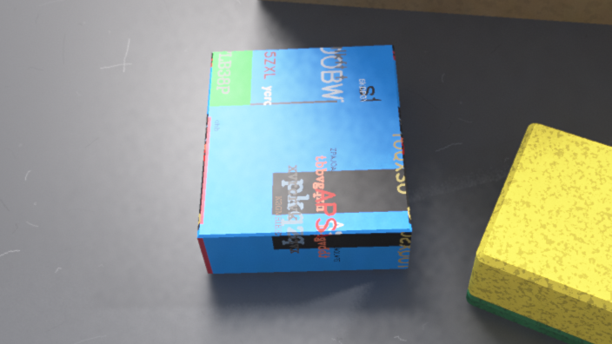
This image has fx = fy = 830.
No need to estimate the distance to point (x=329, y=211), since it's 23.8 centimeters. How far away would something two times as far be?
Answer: 47.6 centimeters.
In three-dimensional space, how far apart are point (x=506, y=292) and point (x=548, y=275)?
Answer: About 1.5 centimeters.
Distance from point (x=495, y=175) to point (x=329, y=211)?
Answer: About 6.4 centimeters.
